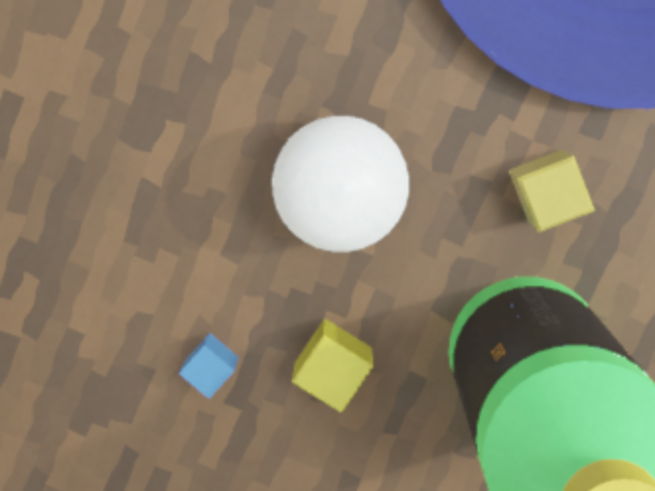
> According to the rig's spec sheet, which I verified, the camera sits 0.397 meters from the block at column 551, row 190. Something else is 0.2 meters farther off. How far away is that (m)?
0.597 meters.
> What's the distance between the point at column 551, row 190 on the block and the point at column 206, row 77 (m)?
0.149 meters.
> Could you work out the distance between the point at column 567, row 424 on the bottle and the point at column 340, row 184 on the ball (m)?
0.117 meters.
